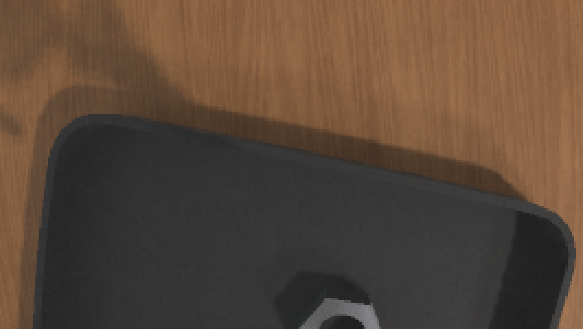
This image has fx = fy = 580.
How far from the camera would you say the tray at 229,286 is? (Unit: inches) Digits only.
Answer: 9.7
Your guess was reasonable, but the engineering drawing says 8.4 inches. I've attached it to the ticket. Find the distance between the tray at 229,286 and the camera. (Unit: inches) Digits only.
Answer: 8.4
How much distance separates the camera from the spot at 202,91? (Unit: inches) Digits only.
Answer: 8.3
